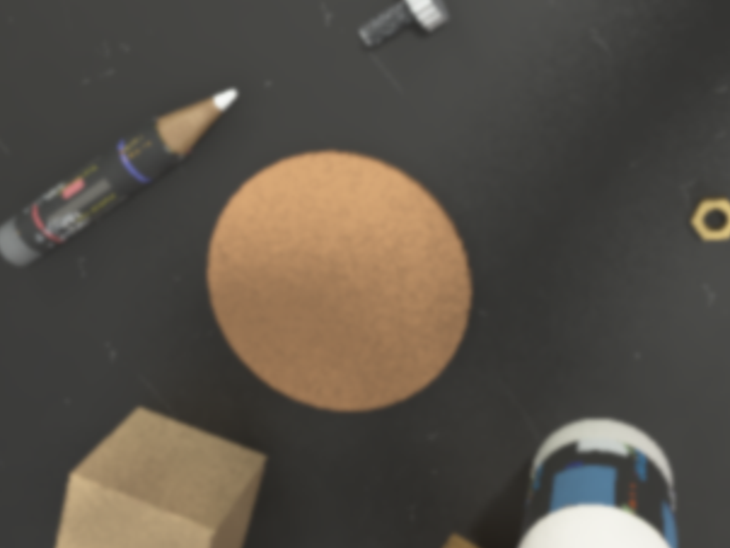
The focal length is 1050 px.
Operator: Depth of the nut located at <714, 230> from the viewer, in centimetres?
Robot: about 35.1 centimeters
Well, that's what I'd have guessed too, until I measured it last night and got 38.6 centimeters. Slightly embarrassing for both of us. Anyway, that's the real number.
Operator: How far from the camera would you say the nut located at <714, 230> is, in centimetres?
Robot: 38.6 centimeters
